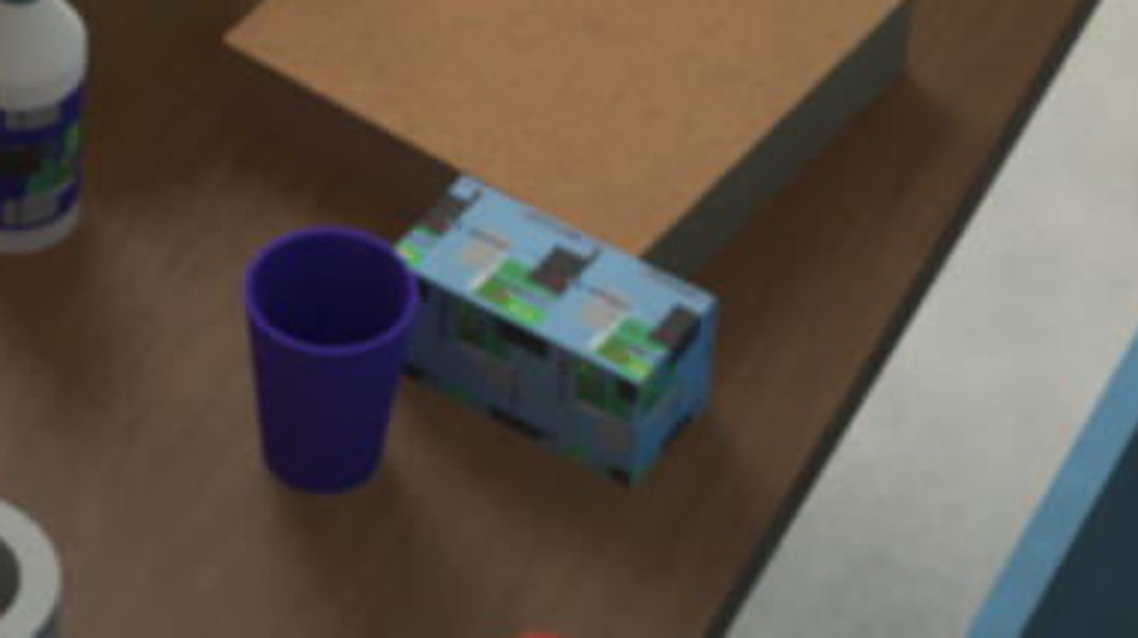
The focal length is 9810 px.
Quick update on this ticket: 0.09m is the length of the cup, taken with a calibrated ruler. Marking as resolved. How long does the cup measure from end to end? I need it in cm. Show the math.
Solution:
Real size = 9.0 cm (your figure)
Answer: 9.0 cm
